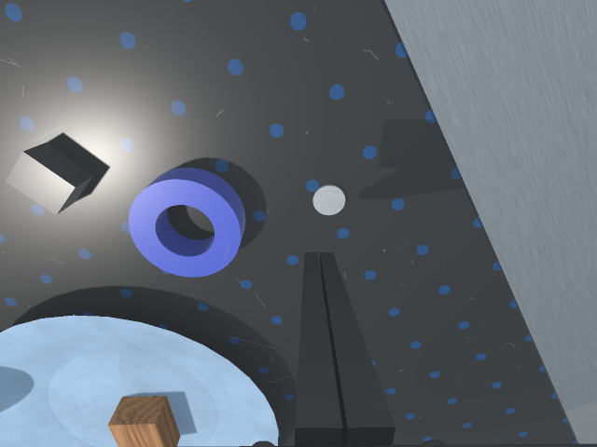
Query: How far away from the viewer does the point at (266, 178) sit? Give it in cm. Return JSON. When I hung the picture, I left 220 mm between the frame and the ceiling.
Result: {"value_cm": 19.6}
